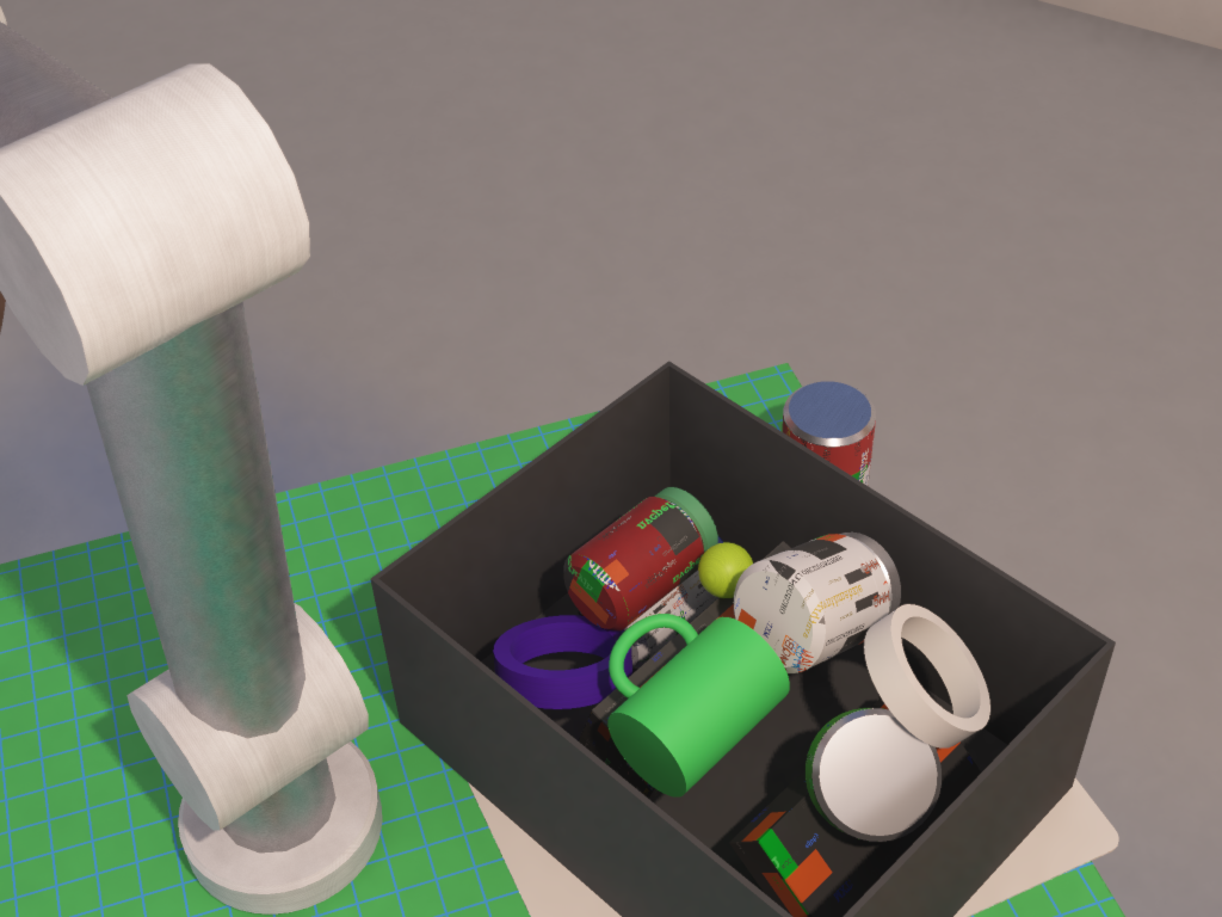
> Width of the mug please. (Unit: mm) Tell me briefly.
Around 118 millimeters across.
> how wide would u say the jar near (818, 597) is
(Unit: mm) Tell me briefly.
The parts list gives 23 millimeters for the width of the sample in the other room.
76 millimeters or so.
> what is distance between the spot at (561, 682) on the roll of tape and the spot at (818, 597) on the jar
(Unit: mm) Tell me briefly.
They're about 191 millimeters apart.
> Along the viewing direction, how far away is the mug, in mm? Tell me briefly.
1091 millimeters from the camera.
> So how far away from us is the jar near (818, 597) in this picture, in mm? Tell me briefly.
The depth is 1106 millimeters.
